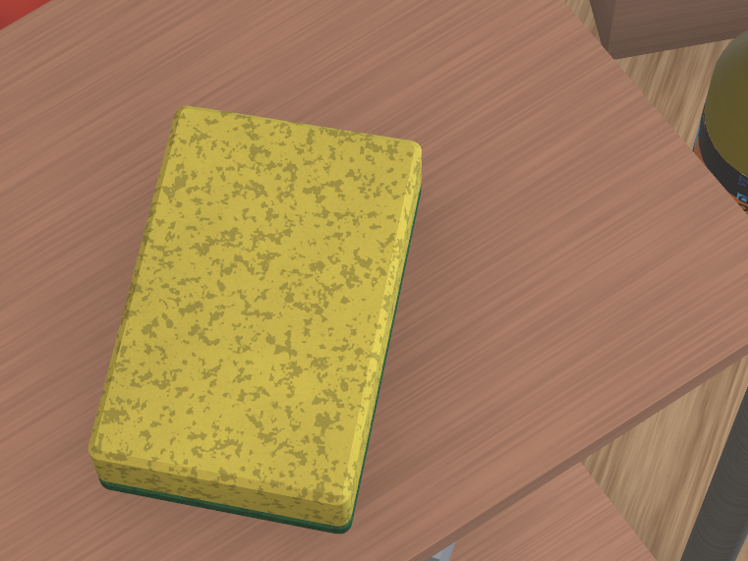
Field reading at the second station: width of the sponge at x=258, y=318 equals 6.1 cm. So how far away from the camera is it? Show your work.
True size ~ 6.1 cm, as given
Opposite edges: (130, 288), (389, 342)
Size in pixels = sqrt((389 - 130)**2 + (342 - 288)**2) = 265 px
Focal length ~ 2190 px
Depth = focal length * true size / size in pixels = 2190 * 6.1 / 265 = 50.4 cm
